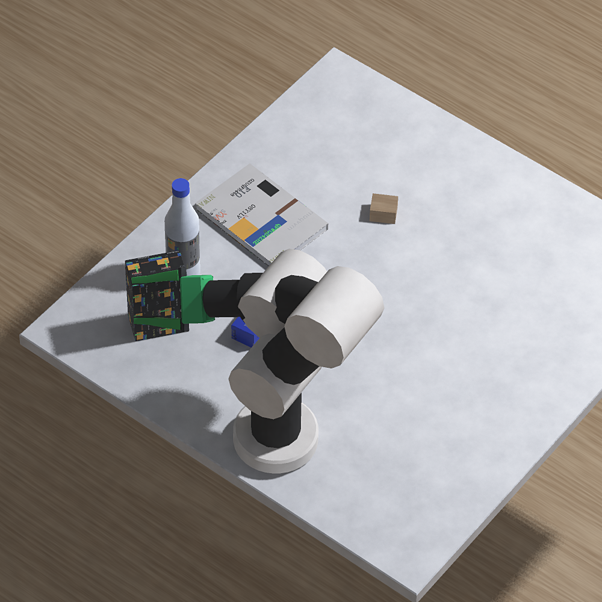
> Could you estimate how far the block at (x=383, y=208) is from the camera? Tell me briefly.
Depth: 494 cm.
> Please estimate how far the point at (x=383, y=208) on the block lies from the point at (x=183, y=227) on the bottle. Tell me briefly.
I get 40 cm.
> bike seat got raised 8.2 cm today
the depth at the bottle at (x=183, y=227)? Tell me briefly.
It's 475 cm away.
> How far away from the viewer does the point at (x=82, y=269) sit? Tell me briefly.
Roughly 586 cm from the viewpoint.
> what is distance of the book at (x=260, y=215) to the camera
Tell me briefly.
Maybe 494 cm.
